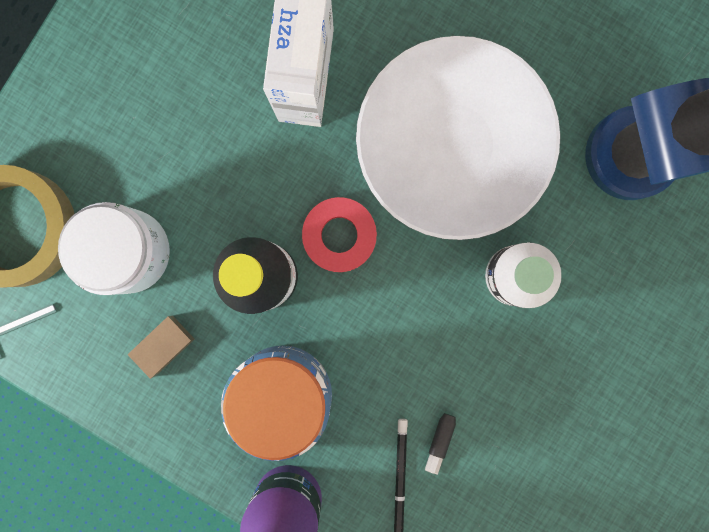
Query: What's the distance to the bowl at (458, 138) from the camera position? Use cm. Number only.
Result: 108.1
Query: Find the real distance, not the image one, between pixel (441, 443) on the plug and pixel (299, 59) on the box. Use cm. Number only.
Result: 37.1
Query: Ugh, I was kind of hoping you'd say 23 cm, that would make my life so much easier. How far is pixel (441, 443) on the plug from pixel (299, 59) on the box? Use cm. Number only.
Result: 37.1
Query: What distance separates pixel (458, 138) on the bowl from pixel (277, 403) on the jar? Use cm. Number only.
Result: 29.6
